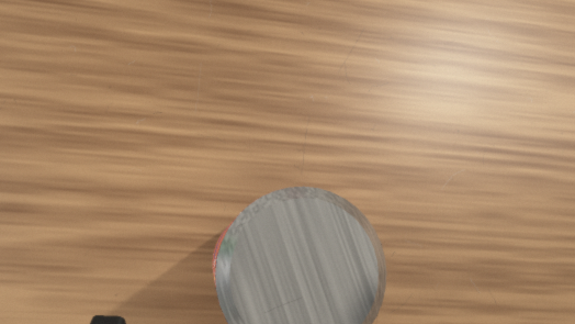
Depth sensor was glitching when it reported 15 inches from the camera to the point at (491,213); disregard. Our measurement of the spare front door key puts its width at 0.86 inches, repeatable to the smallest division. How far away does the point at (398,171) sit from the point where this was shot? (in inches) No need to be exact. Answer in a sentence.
Along the camera's viewing axis, the point at (398,171) is 12 inches out.
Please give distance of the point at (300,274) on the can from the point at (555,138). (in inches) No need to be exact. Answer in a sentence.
The segment joining the point at (300,274) on the can and the point at (555,138) has a length of 10 inches.
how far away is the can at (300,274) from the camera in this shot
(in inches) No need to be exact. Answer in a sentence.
Measured from the camera, the can at (300,274) is 6 inches away.
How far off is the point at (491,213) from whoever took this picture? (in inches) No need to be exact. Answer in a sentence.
The distance between the lens and the point at (491,213) is 12 inches.
